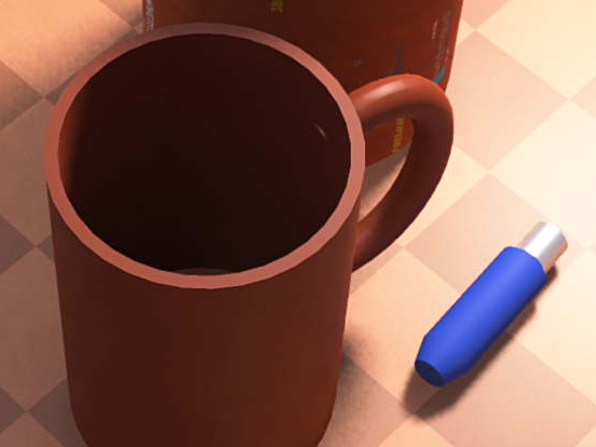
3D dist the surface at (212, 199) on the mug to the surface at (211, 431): 0.07 m.
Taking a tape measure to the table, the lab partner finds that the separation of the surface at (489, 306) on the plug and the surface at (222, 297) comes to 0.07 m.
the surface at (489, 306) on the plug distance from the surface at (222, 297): 0.07 m.
